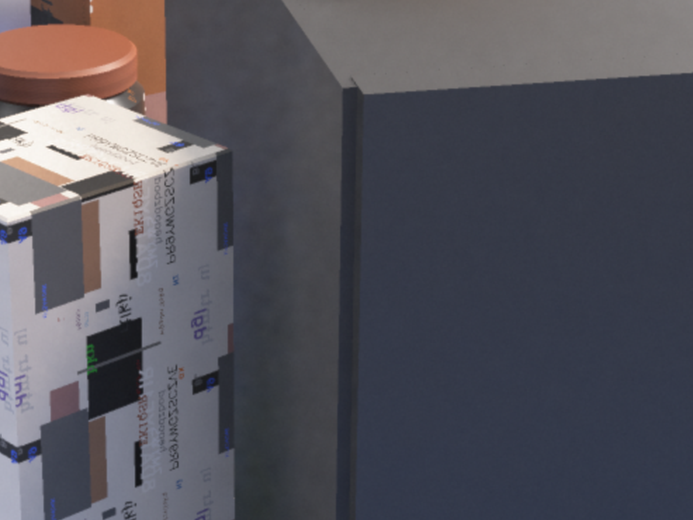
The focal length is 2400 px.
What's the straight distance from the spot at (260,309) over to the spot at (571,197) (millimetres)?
About 142 millimeters.
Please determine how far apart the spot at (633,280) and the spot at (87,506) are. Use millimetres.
roughly 165 millimeters
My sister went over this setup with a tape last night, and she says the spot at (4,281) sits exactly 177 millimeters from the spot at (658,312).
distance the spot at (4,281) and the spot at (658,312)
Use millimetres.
It's 177 millimeters.
